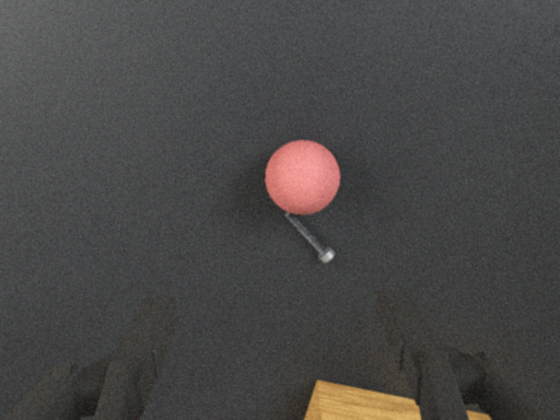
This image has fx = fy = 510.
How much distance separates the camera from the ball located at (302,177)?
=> 20.9 cm.
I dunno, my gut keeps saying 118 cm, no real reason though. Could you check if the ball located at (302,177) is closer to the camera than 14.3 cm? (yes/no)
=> No.
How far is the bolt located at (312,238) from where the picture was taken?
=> 24.7 cm.
